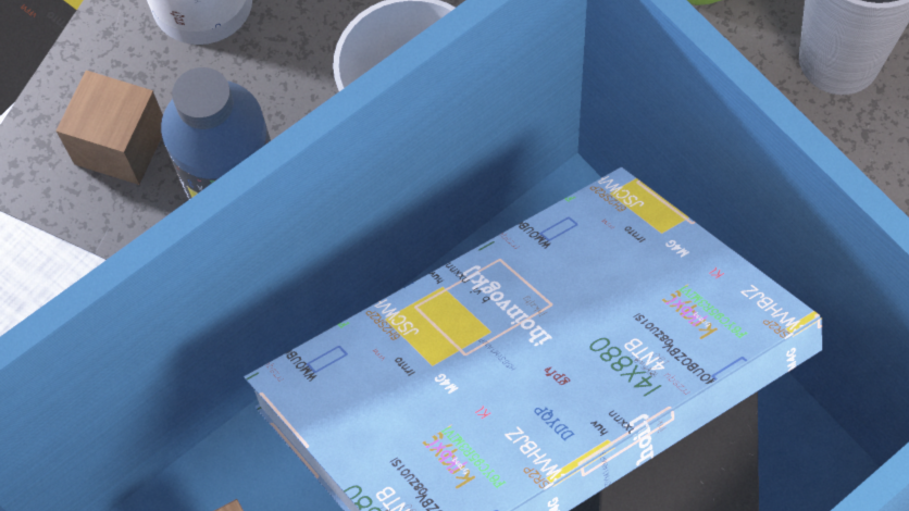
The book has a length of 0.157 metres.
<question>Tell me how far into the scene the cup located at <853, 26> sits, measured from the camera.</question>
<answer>Around 0.686 metres.</answer>
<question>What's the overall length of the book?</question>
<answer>0.157 metres.</answer>
